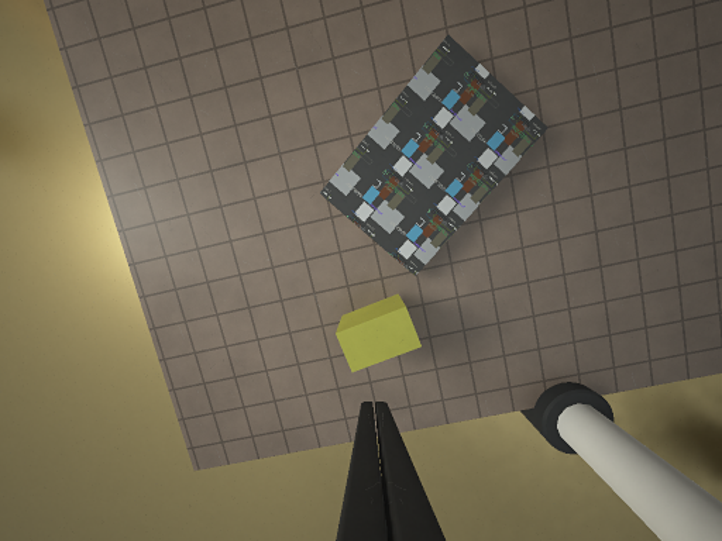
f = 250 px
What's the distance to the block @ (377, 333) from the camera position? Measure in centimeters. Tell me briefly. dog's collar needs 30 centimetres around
Its depth is about 26 centimetres.
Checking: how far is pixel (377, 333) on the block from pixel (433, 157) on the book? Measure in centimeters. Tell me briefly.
Straight line: 21 centimetres.
